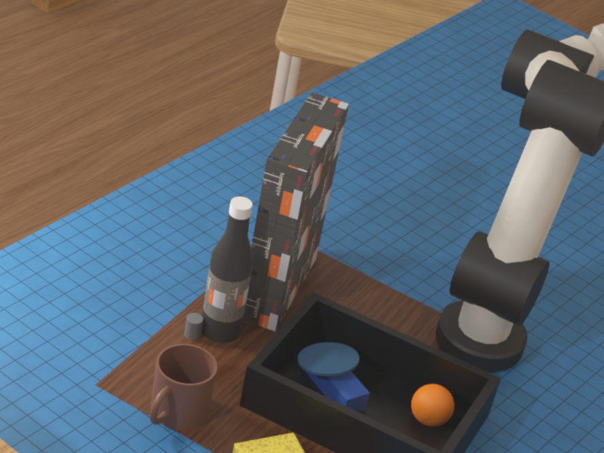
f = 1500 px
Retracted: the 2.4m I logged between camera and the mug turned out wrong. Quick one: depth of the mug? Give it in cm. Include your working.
Physical size ~ 8.0 cm
Opposite edges: (154, 383), (213, 391)
Size in pixels = sqrt((213 - 154)**2 + (391 - 383)**2) = 60 px
Distance = focal length * physical size / size in pixels = 1500 * 8.0 / 60 = 200.0 cm
